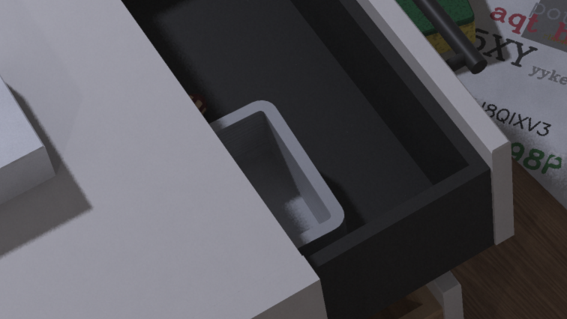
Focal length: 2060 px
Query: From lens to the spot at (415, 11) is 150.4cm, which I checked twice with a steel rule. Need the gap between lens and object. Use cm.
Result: 150.4
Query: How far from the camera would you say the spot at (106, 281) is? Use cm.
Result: 113.1
